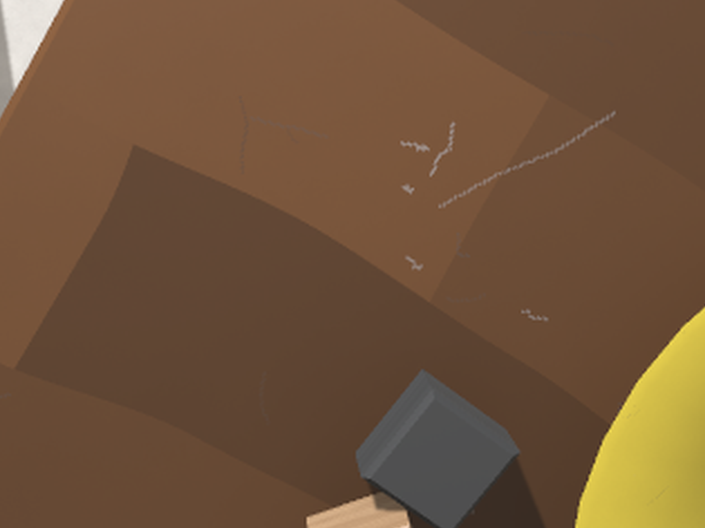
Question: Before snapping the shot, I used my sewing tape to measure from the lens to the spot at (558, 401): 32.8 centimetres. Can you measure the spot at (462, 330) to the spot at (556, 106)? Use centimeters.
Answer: 6.7

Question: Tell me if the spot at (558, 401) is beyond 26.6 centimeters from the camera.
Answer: Yep

